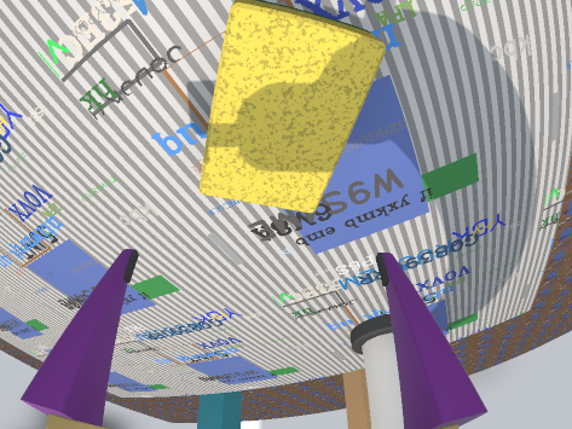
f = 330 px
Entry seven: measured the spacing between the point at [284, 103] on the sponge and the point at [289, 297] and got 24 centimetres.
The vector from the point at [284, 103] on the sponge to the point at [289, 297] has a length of 24 centimetres.
